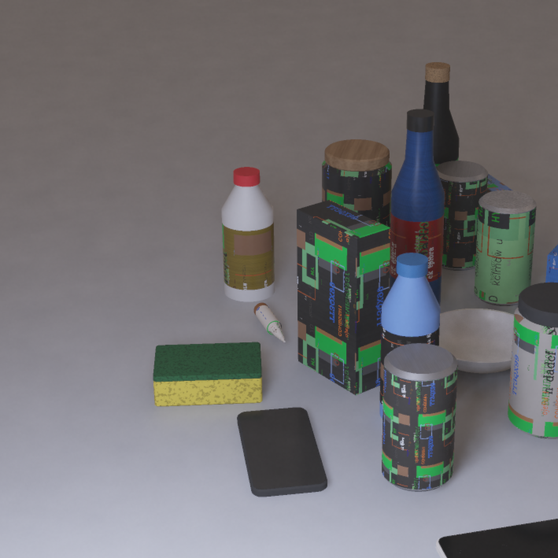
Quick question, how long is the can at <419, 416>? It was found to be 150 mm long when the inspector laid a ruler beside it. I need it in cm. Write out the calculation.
Real size = 15.0 cm (as stated)
Answer: 15.0 cm
